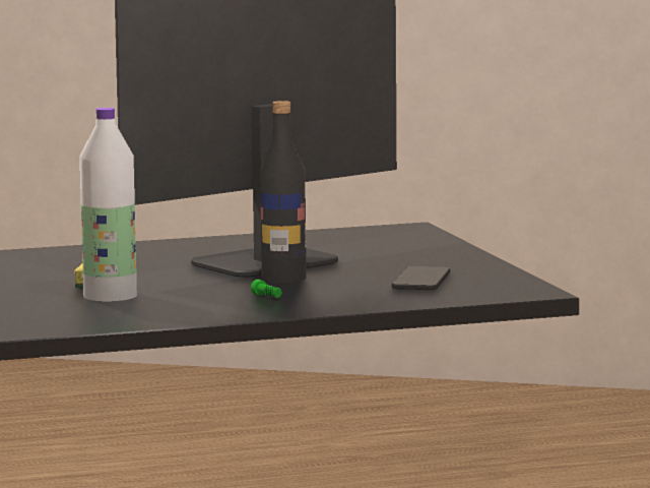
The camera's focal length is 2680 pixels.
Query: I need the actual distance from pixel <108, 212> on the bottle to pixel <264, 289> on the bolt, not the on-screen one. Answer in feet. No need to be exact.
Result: 1ft
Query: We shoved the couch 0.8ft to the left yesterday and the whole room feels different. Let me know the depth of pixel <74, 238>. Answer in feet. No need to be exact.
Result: 24ft
